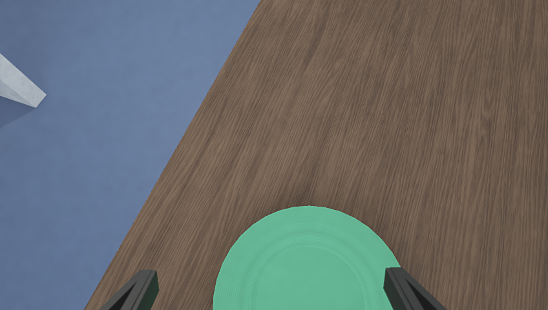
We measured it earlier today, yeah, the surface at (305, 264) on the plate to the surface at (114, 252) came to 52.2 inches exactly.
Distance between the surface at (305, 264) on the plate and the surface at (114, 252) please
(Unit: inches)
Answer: 52.2 inches.
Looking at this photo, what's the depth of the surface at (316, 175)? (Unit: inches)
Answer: Approximately 16.7 inches.
